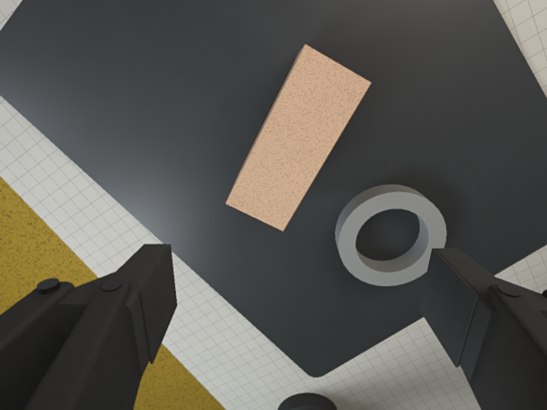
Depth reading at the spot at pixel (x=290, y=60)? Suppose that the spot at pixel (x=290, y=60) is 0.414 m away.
0.414 m.
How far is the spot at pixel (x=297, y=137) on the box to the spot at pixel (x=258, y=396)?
Around 0.543 m.
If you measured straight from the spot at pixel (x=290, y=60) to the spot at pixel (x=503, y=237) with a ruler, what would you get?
Around 0.409 m.
